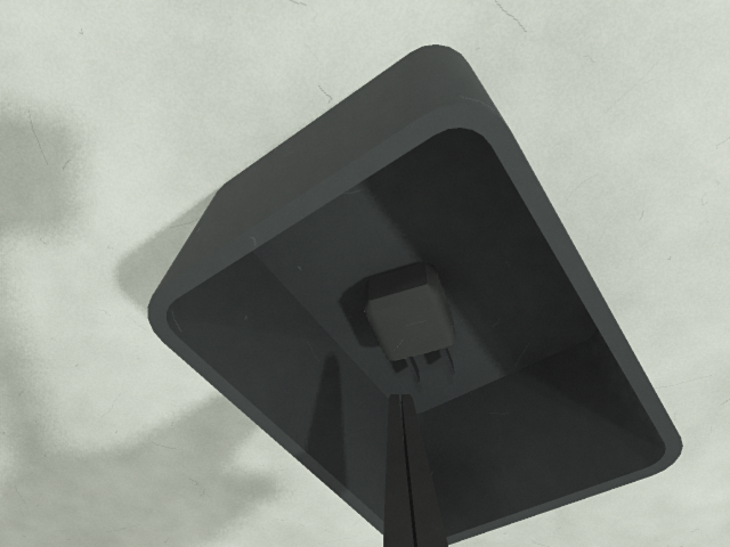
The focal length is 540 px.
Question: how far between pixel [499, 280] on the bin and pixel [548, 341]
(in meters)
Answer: 0.033 metres.

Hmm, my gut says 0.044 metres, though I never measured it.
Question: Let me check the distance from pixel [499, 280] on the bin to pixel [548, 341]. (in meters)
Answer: 0.033 metres.

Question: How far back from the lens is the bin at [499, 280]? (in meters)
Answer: 0.18 metres.

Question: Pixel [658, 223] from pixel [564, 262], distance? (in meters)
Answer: 0.078 metres.

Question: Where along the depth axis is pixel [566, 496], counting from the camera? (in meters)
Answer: 0.156 metres.

